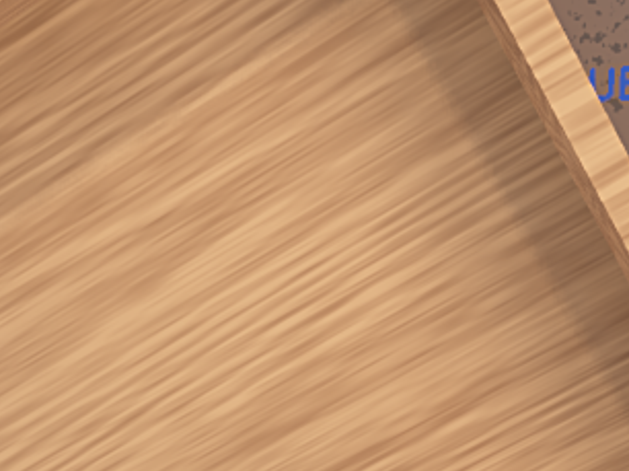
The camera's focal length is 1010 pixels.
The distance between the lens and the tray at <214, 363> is 23.4 cm.
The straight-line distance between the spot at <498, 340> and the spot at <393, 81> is 6.3 cm.
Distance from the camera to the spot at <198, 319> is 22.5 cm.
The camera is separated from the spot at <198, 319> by 22.5 cm.
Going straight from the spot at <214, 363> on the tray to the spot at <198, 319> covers 1.1 cm.
